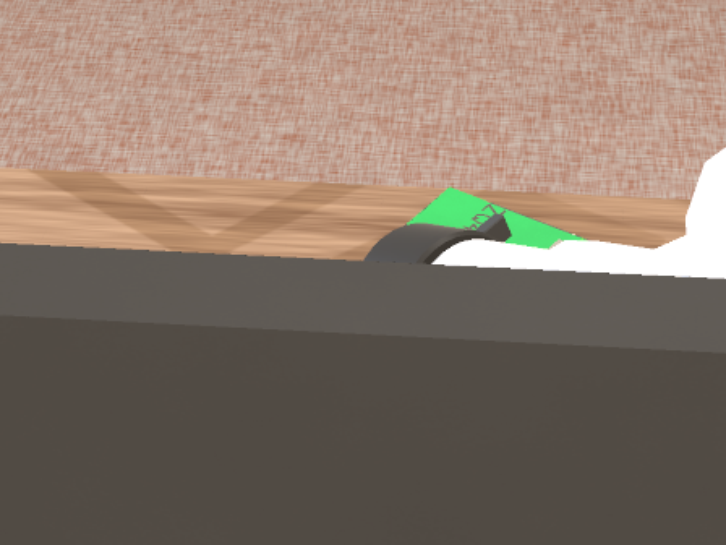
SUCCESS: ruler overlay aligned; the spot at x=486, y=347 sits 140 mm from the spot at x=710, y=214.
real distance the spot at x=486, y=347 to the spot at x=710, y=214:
140 mm
